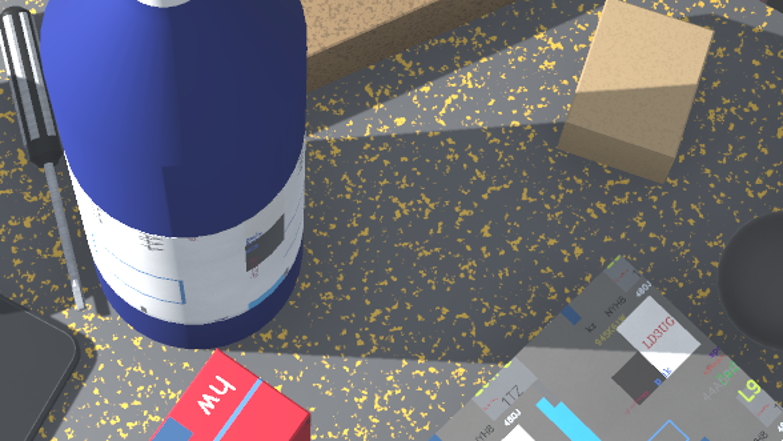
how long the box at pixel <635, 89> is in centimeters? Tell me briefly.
I'd say 6.7 cm.
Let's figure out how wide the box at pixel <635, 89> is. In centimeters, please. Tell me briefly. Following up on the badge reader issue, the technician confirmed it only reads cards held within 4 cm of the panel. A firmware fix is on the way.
About 4.7 cm across.
